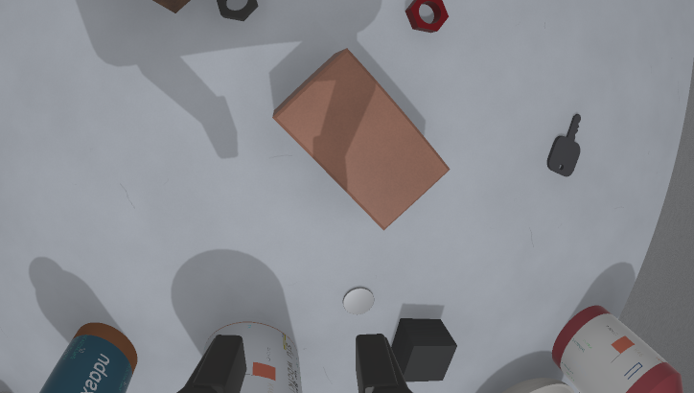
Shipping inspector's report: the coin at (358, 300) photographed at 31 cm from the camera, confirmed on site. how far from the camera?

31 cm

